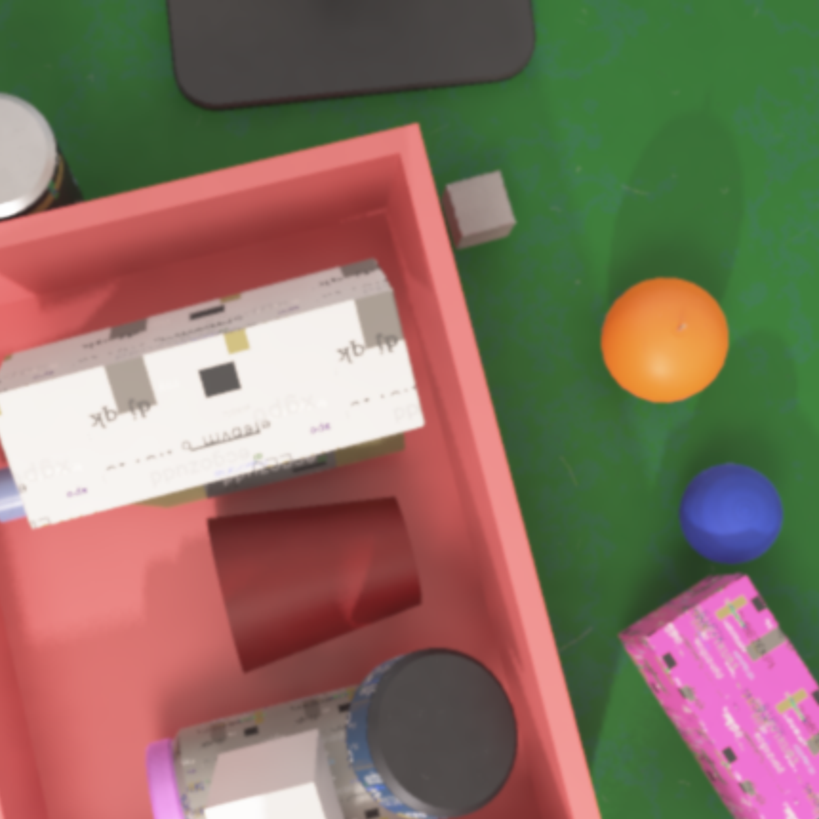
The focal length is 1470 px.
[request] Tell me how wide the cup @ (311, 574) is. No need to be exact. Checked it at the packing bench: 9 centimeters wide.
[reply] 9 centimeters.
